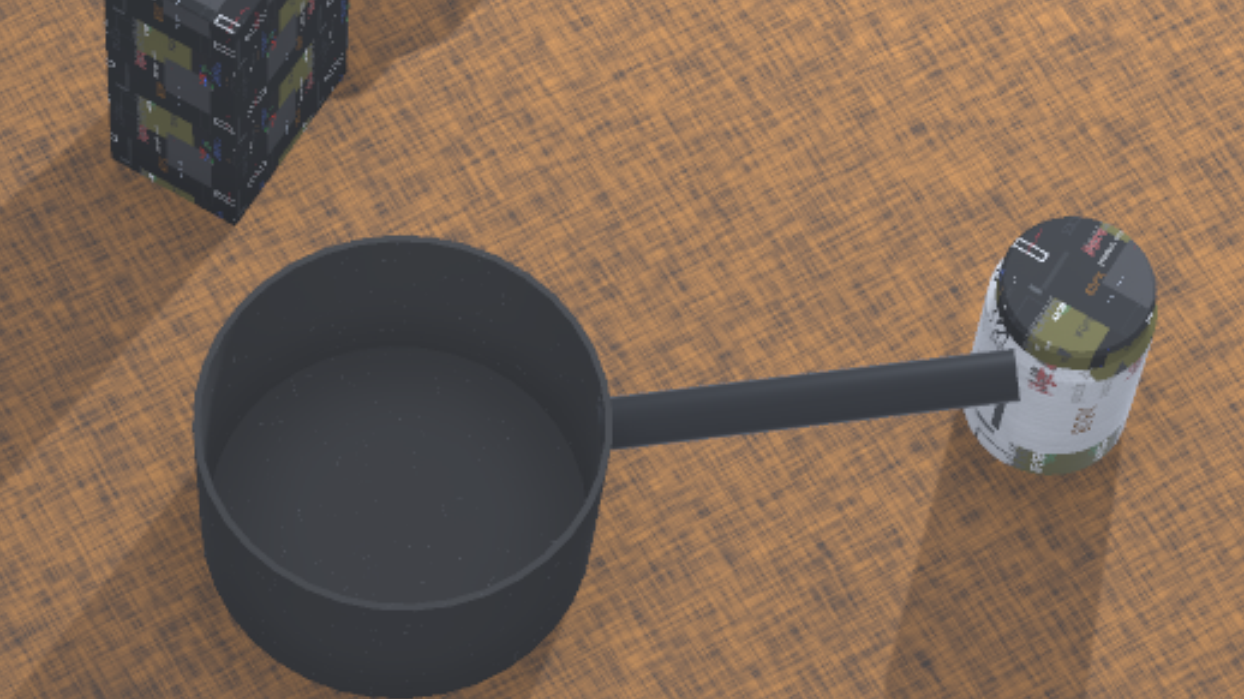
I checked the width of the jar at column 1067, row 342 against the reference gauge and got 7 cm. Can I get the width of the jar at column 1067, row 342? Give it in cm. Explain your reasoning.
Actual span ≈ 7.0 cm (given)
There's nothing to calculate: the width is 7.0 cm.
